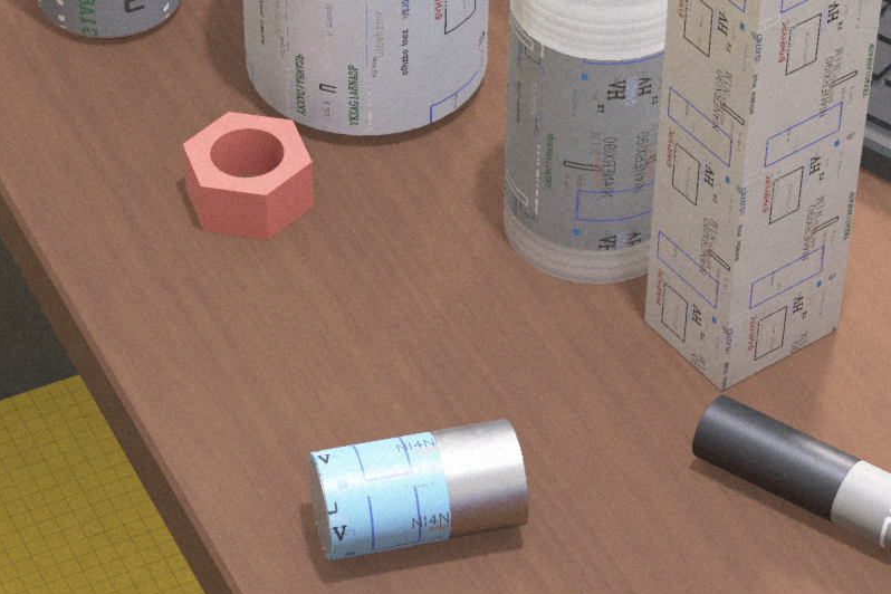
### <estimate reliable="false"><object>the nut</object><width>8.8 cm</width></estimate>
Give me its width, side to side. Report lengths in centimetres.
About 4.2 cm

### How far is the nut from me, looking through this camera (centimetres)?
About 107.4 cm

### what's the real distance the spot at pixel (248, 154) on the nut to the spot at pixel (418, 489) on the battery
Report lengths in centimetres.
About 18.3 cm

